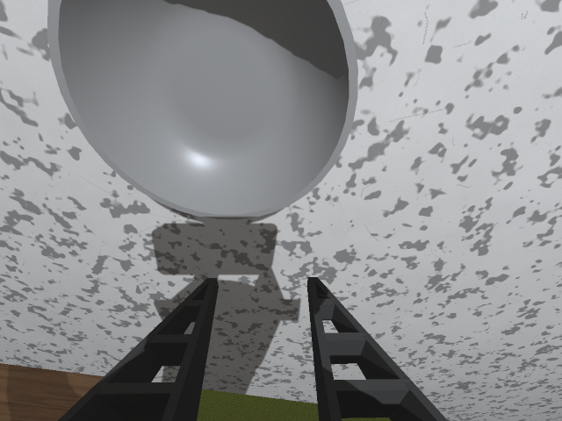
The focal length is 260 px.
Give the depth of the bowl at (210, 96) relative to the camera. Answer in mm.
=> 114 mm
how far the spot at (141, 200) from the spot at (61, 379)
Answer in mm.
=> 1749 mm
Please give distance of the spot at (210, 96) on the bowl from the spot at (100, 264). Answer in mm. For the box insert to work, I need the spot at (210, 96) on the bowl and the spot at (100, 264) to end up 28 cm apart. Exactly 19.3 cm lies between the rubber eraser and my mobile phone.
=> 153 mm
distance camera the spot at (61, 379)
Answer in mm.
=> 1303 mm
